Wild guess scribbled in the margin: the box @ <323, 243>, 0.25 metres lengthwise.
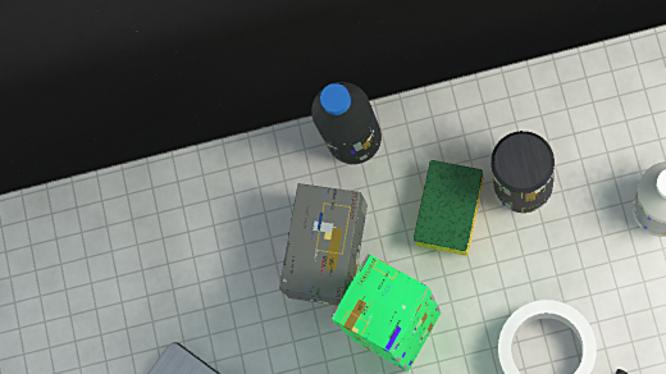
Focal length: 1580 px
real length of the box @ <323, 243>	0.12 metres
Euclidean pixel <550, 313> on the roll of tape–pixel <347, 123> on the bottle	0.29 metres
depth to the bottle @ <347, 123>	1.65 metres
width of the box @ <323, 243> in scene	0.08 metres
